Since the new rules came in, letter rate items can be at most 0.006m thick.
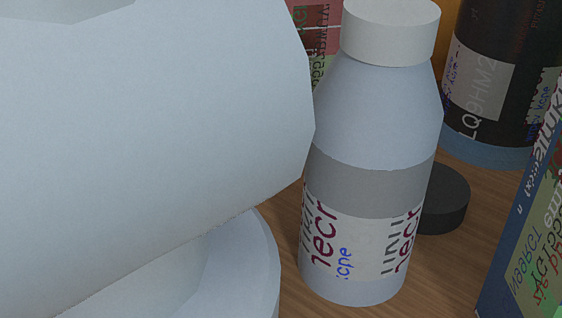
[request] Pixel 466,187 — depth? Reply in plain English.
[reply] Relative to the camera, pixel 466,187 sits at a depth of 0.269m.
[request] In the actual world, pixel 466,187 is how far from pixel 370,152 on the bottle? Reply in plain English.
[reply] The direct distance between pixel 370,152 on the bottle and pixel 466,187 works out to 0.106m.
